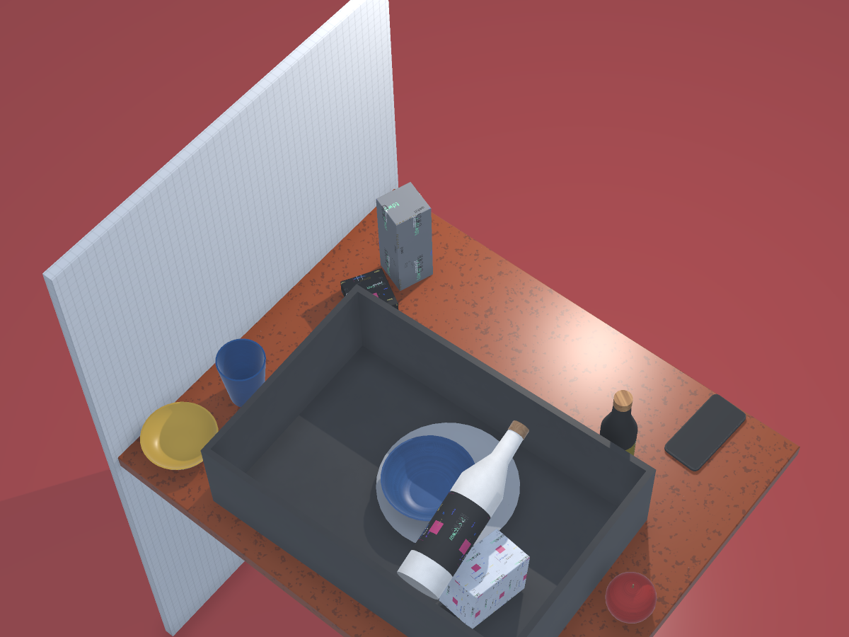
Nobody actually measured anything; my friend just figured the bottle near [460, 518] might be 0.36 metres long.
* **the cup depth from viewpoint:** 3.07 metres.
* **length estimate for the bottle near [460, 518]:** 0.31 metres.
